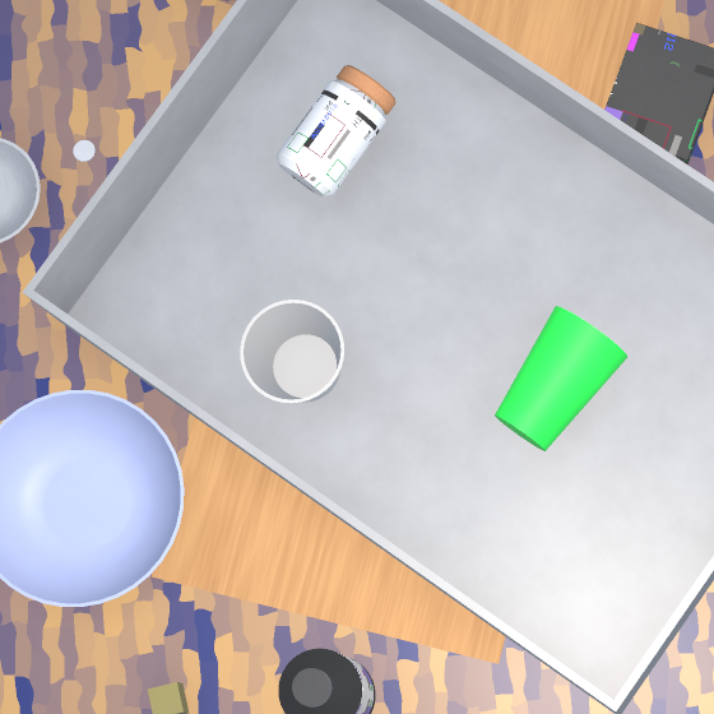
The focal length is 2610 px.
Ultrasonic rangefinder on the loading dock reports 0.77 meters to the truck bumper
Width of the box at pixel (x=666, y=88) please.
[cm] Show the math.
Distance from the camera ~ 226.4 cm
Endpoints: (618, 75), (706, 108)
Span in the image = sqrt((706 - 618)**2 + (108 - 75)**2) = 94 px
True span = distance from the camera * span in the image / focal length = 226.4 * 94 / 2610 = 8.2 cm
